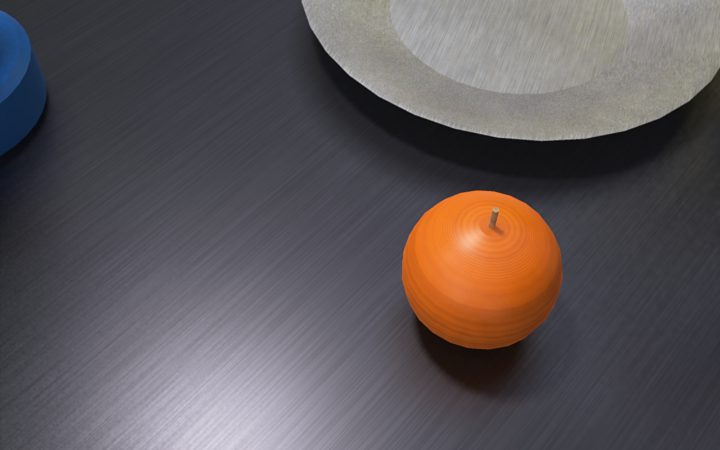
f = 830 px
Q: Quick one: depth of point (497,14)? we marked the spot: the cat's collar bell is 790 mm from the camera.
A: 471 mm
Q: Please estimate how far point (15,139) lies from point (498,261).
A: 245 mm
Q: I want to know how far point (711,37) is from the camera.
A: 438 mm
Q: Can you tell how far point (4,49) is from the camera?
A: 400 mm
